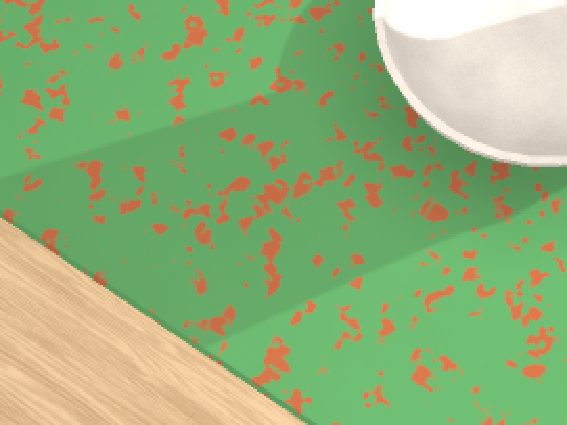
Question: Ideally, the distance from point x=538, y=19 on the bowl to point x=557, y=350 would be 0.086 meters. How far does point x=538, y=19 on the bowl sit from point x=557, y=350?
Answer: That's roughly 0.131 meters.

